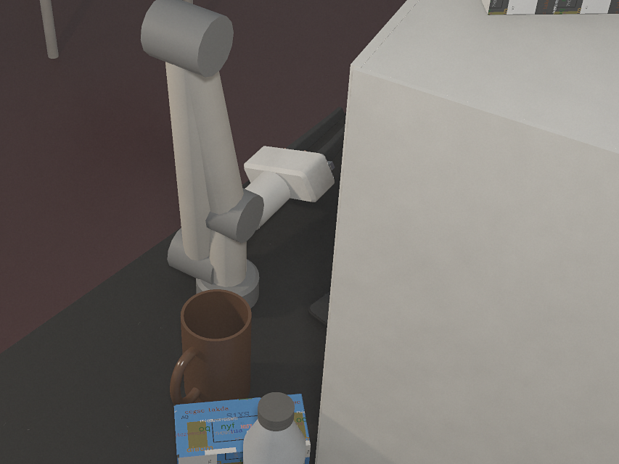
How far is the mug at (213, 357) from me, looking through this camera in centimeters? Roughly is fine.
97
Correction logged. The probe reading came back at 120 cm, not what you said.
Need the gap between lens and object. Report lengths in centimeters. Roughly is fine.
120
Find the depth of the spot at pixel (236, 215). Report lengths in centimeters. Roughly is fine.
127
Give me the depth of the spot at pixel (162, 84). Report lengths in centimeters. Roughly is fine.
330
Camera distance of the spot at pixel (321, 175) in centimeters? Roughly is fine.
145
